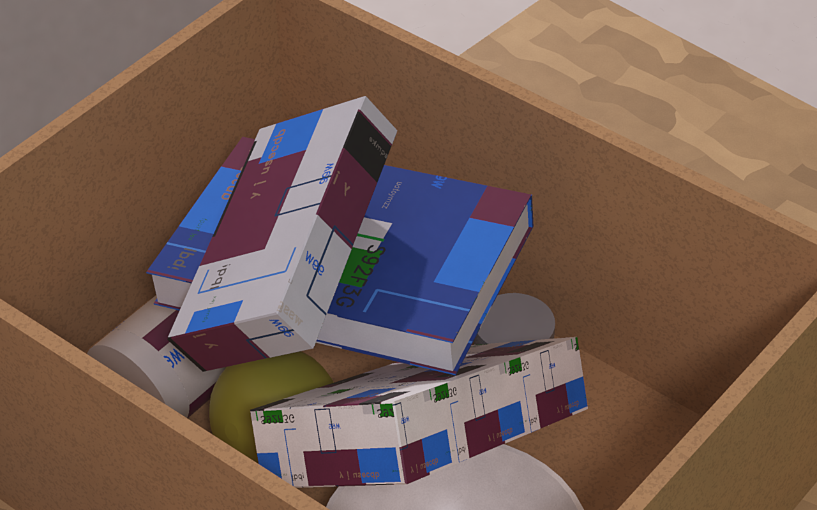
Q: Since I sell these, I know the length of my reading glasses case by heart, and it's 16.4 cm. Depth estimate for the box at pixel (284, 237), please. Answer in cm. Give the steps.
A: Real span ~ 15.3 cm
Endpoints: (230, 365), (346, 102)
Span in pixels = sqrt((346 - 230)**2 + (365 - 102)**2) = 287 px
Focal length ~ 1990 px
Distance = focal length * real span / span in pixels = 1990 * 15.3 / 287 = 106.1 cm
